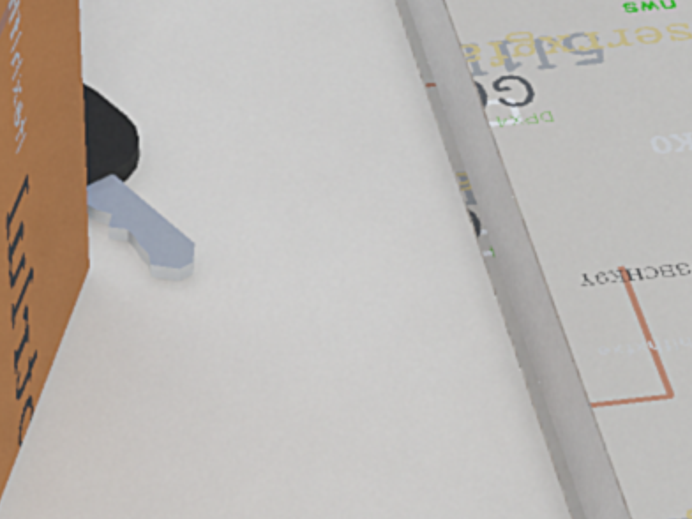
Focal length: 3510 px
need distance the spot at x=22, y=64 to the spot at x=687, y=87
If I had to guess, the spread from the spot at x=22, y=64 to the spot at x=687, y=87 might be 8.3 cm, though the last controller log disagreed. 9.7 cm
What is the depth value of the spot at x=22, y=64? 41.1 cm
